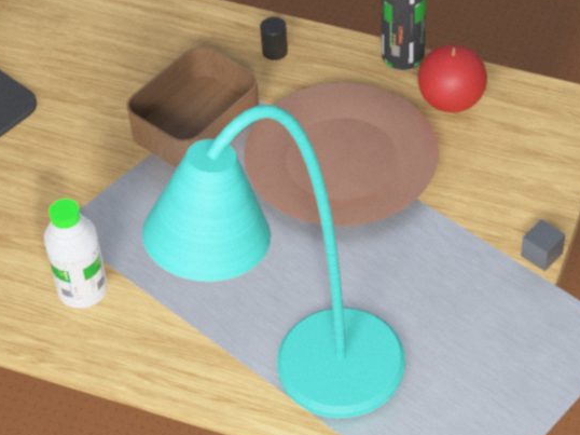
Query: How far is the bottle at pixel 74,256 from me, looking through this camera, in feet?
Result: 5.3 feet.
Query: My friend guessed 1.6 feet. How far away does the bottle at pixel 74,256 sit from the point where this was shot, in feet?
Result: 5.3 feet.
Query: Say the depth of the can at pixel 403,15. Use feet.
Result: 5.9 feet.
